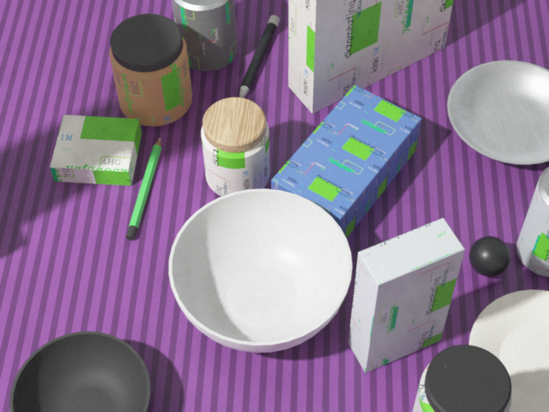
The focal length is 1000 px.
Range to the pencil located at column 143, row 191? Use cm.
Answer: Close to 112.4 cm.
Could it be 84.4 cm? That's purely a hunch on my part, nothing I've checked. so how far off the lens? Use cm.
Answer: It's 112.4 cm away.
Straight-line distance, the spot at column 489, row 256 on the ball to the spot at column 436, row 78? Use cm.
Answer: Approximately 28.7 cm.
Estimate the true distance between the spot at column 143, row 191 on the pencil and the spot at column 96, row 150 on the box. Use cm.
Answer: It's about 7.3 cm.
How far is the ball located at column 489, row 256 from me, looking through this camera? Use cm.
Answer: About 103.6 cm.
